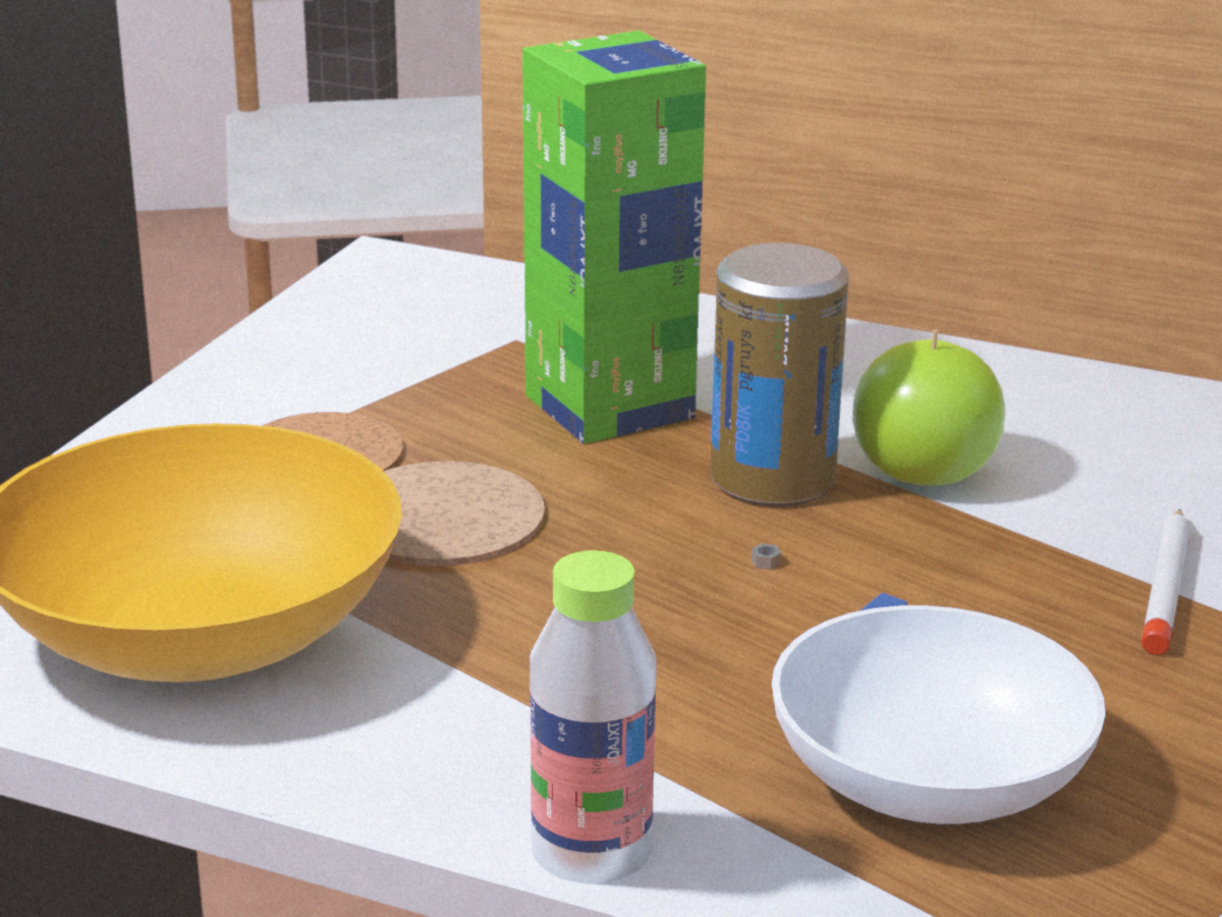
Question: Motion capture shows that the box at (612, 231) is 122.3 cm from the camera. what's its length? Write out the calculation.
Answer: Depth: about 122.3 cm (given)
Edge pixels: (614, 34), (614, 436)
Span in the image = 436 - 34 = 402 px
Focal length: about 2190 px
True span = depth * span in the image / focal length = 122.3 * 402 / 2190 = 22.4 cm
